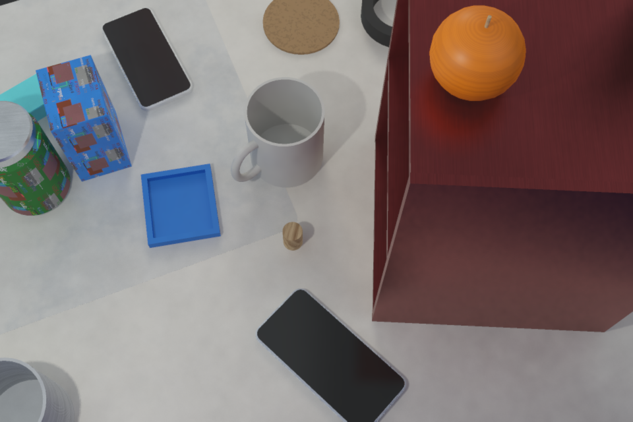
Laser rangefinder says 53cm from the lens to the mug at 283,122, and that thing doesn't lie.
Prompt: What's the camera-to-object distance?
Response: 53cm

